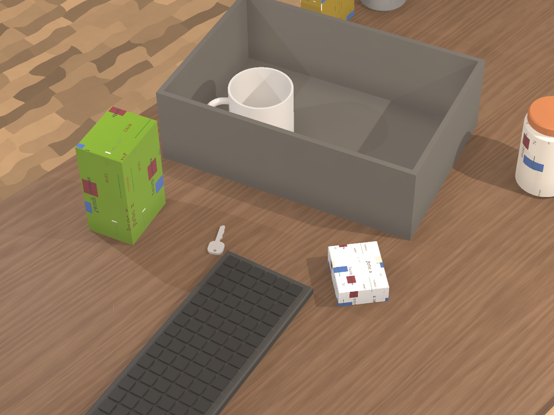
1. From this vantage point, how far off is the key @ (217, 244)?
The depth is 1.67 m.
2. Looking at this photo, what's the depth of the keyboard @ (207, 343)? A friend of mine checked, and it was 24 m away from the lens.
About 1.54 m, going by the photo. Is 24 m a typo?
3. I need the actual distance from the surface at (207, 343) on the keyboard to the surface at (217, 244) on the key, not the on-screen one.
Around 0.18 m, point to point.
